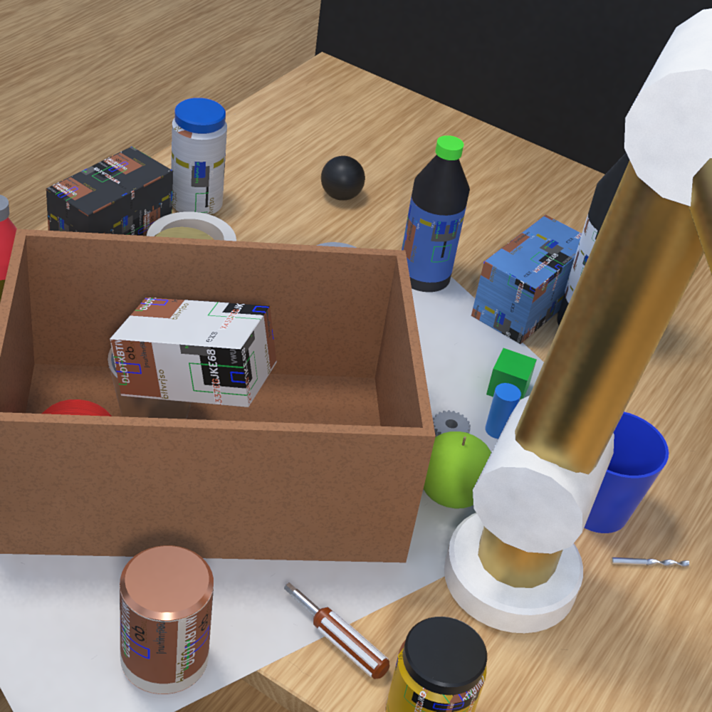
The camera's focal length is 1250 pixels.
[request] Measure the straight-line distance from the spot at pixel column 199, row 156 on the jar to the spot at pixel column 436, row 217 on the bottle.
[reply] Roughly 29.3 cm.
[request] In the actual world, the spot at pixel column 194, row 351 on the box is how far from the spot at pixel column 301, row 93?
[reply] Roughly 77 cm.
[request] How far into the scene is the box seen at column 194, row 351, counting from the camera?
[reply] Roughly 111.8 cm.
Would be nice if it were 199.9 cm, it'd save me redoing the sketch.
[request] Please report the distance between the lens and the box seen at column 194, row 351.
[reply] Roughly 111.8 cm.
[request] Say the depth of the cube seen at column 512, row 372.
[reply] Roughly 133.2 cm.
